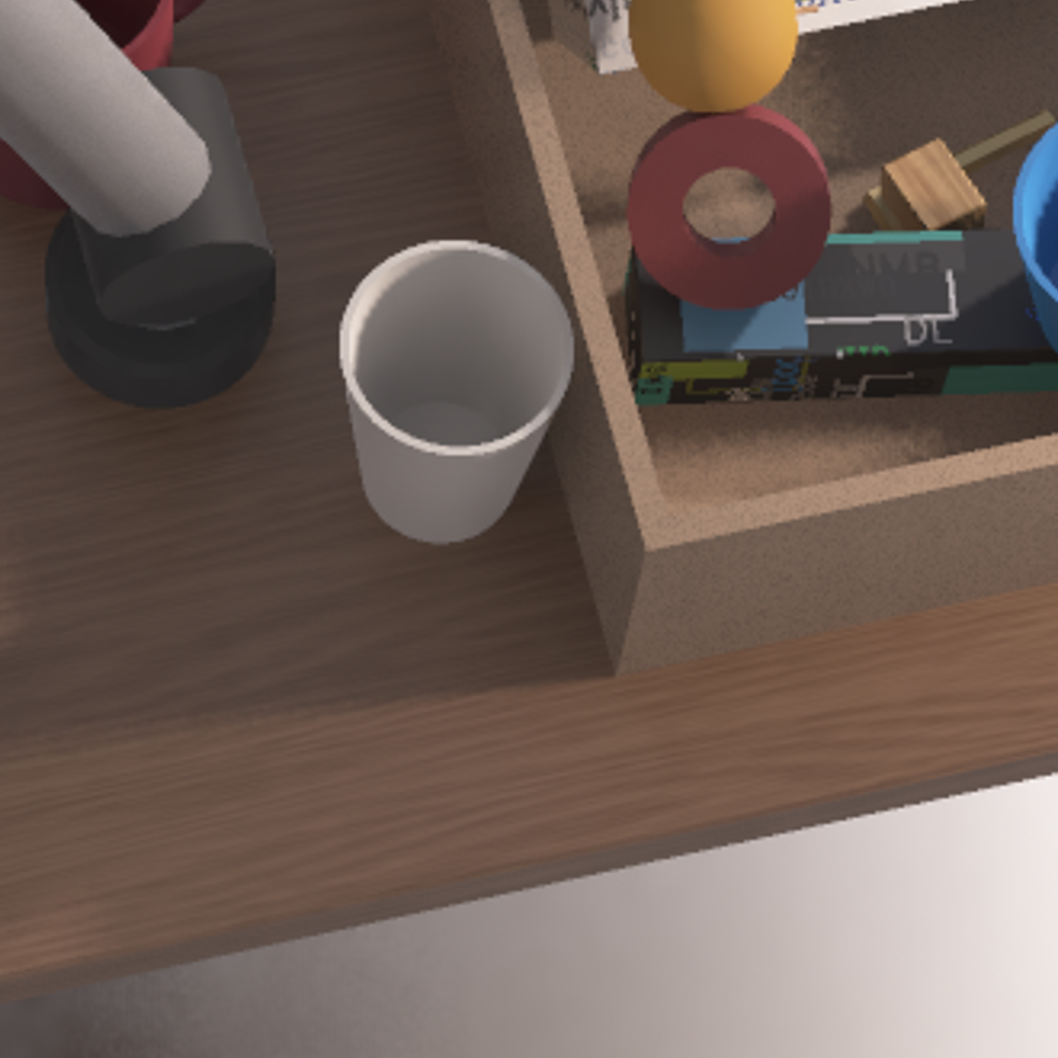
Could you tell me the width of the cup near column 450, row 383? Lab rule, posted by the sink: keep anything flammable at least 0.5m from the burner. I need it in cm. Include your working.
Depth ≈ 190.1 cm
Edges: (347, 391), (562, 391)
Apparent size = 562 - 347 = 215 px
Focal length ≈ 5570 px
Physical size = depth · apparent size / focal length = 190.1 · 215 / 5570 = 7.3 cm
